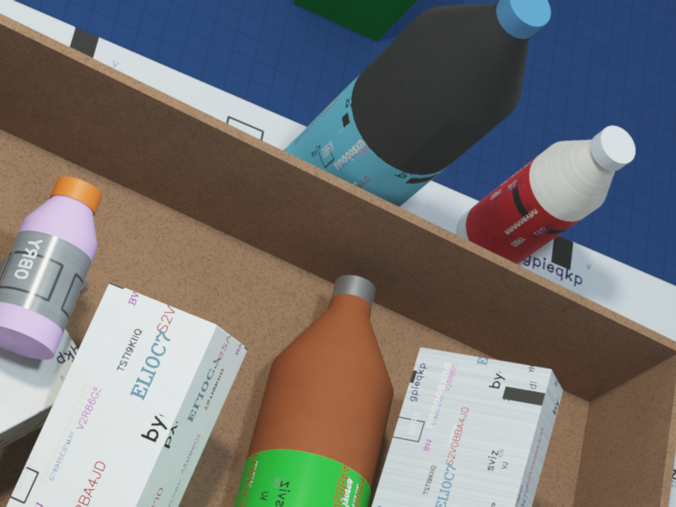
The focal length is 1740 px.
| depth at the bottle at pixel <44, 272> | 105.2 cm. |
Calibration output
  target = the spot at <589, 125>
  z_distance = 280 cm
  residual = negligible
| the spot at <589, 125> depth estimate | 280 cm. |
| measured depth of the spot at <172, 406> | 104.1 cm. |
